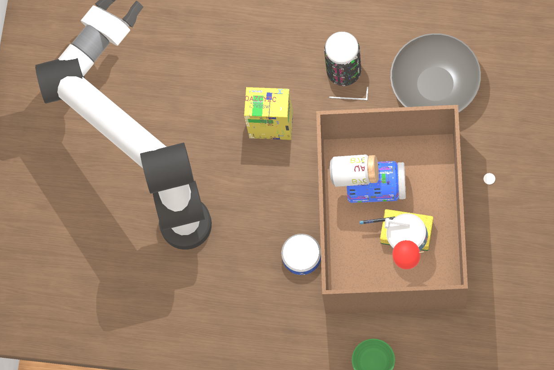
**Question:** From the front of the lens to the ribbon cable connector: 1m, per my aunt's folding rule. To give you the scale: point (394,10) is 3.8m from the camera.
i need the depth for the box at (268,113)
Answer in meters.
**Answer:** 3.62m

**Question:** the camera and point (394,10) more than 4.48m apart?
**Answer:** no

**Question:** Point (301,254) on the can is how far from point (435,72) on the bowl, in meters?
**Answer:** 0.42m

